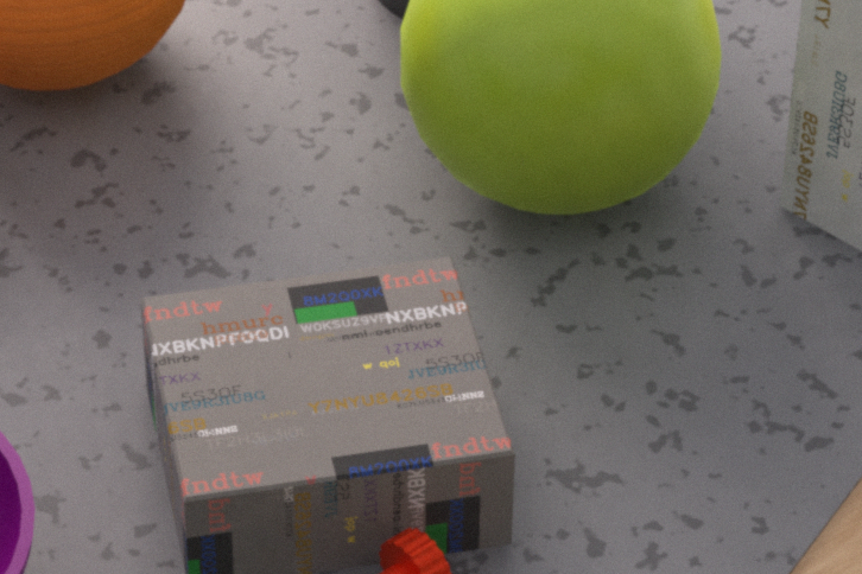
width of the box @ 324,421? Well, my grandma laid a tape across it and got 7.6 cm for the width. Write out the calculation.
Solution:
Physical size = 7.6 cm (your figure)
No estimate is needed, so the answer is 7.6 cm.
